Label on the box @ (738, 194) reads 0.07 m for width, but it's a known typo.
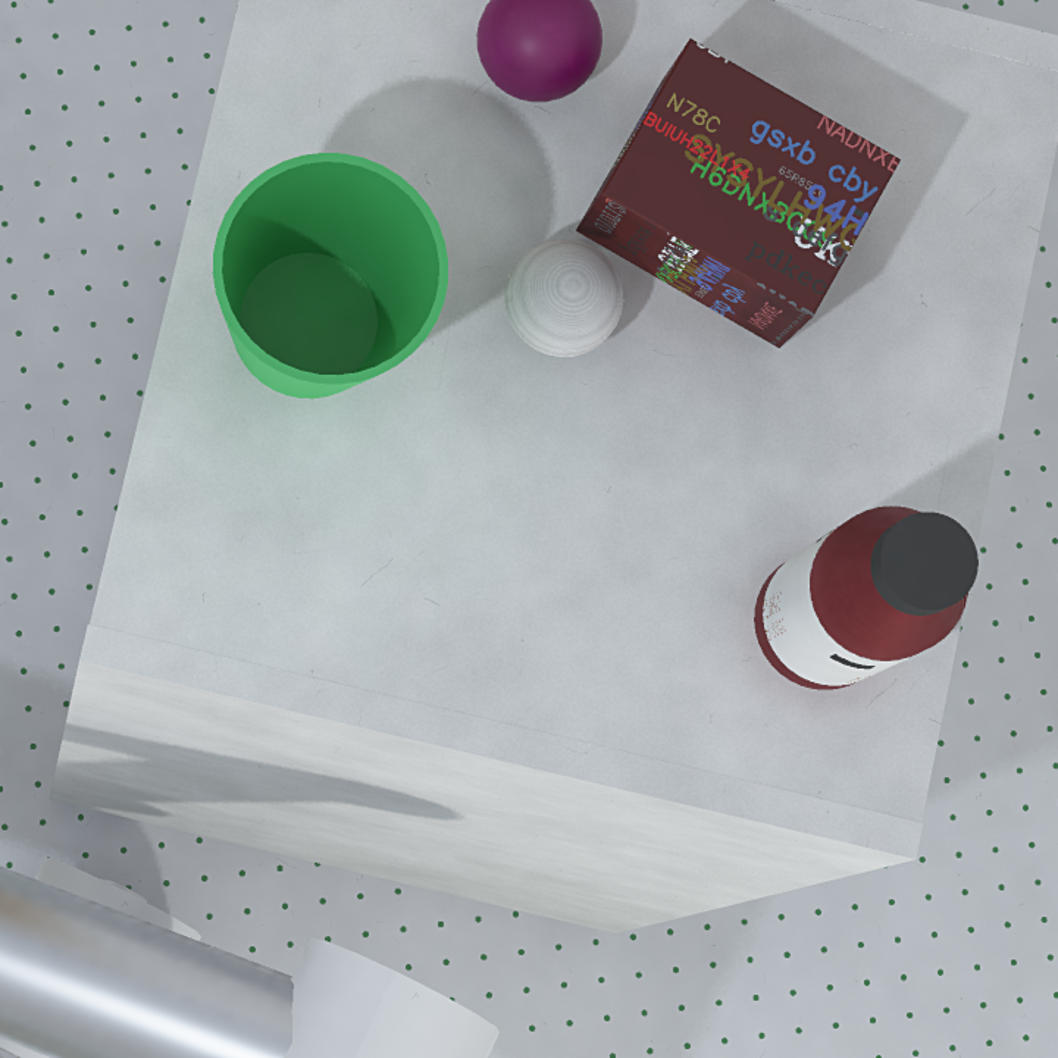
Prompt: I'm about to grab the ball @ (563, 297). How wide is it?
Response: Around 0.04 m

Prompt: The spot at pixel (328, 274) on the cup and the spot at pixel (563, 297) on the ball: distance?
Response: Around 0.08 m

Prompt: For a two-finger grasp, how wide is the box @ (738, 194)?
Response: Around 0.08 m

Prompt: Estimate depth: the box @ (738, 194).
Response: Around 1.21 m

